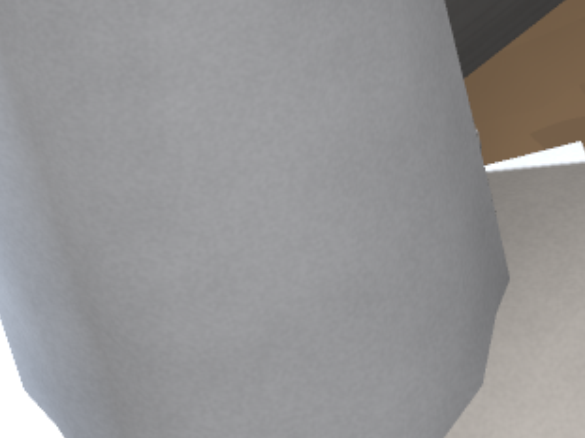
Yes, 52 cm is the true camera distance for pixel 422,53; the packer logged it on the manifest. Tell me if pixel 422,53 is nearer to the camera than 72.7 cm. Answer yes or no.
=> yes
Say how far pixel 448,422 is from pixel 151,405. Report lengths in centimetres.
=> It comes to 3.7 cm.
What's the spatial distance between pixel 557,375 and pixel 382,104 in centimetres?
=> 4.7 cm
